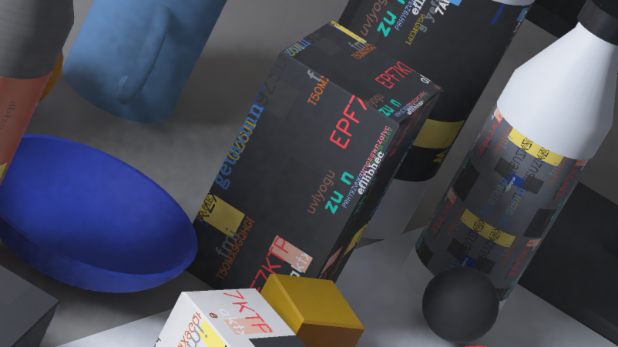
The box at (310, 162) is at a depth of 89.1 centimetres.
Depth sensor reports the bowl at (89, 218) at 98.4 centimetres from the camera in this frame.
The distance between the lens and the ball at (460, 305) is 102.9 centimetres.
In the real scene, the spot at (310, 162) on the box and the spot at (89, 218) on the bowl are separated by 12.2 centimetres, point to point.
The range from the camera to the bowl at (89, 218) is 98.4 centimetres.
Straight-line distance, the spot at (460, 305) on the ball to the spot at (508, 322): 8.7 centimetres.
